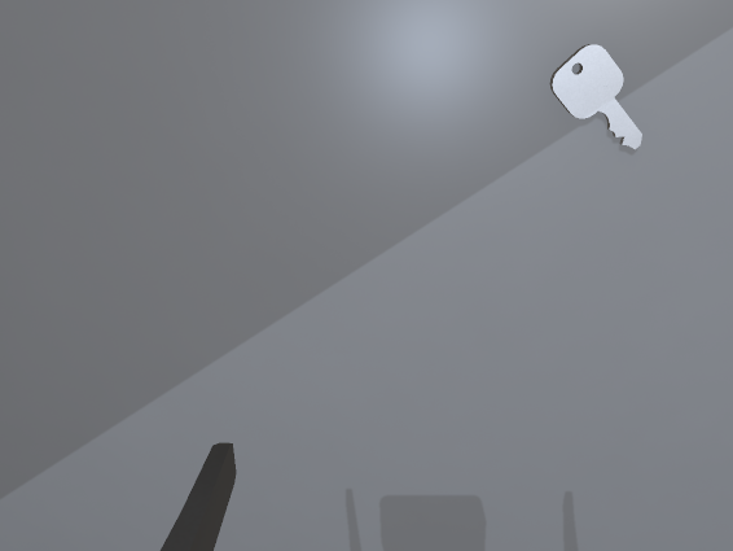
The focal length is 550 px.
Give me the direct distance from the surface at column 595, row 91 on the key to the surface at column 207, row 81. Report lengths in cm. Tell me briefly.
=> Approximately 14.6 centimeters.
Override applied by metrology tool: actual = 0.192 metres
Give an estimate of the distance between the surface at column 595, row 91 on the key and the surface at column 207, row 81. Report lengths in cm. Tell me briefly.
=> Straight line: 19.2 centimeters.
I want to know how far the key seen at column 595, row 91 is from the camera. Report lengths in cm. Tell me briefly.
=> It's 27.1 centimeters away.
